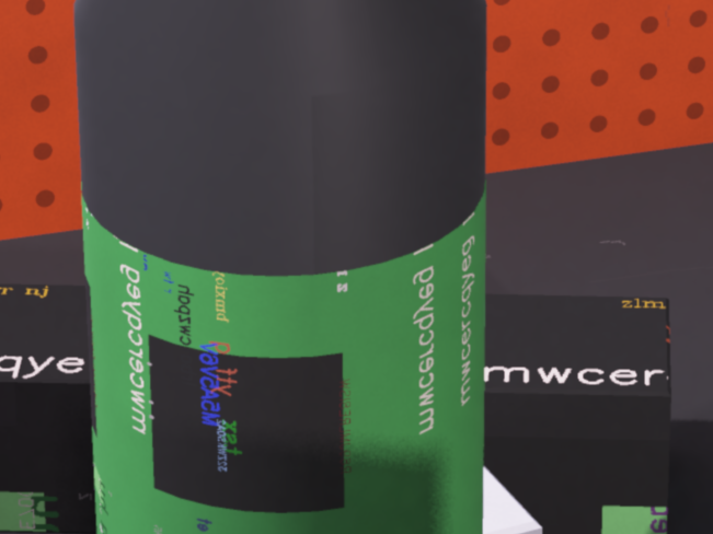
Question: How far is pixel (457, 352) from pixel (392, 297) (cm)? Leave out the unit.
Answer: 2.5

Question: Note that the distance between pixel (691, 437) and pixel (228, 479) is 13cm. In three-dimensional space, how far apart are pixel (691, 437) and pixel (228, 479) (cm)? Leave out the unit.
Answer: 13

